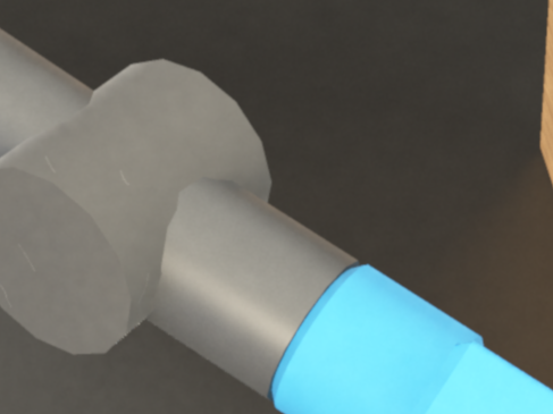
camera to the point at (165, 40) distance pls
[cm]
290 cm.
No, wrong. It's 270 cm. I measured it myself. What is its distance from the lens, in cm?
270 cm.
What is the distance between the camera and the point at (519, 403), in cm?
48.5 cm.
